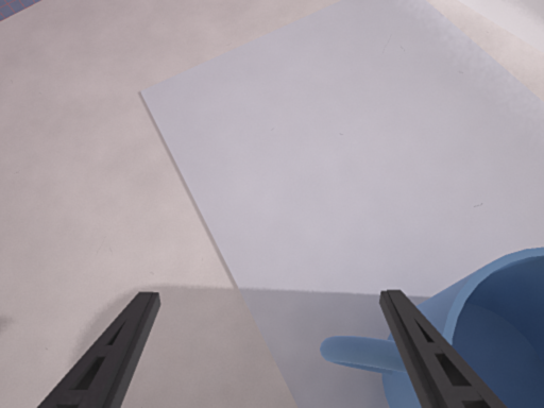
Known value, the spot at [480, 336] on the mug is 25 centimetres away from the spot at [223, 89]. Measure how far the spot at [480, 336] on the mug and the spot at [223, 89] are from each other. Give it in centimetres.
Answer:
25 centimeters.
